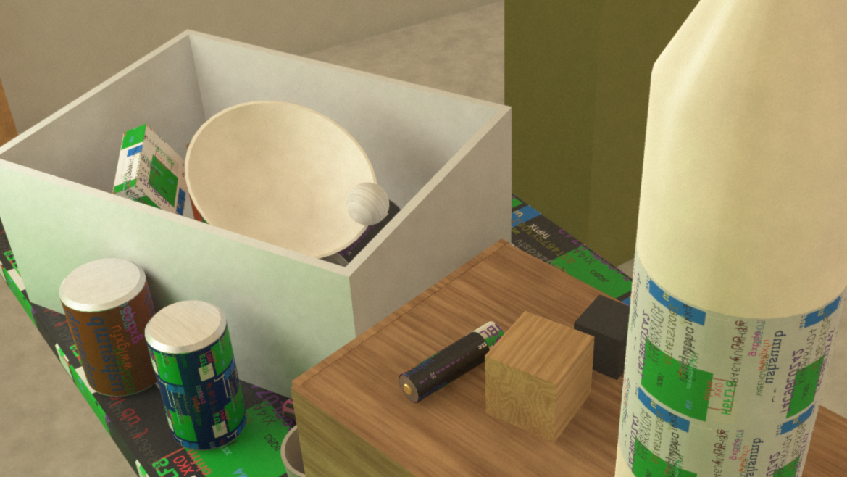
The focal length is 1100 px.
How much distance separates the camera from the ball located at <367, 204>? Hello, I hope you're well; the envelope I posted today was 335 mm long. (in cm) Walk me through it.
Physical size ≈ 3.9 cm
Edges: (345, 203), (388, 203)
Size in the image = 388 - 345 = 43 px
Depth = focal length * physical size / size in the image = 1100 * 3.9 / 43 = 99.8 cm
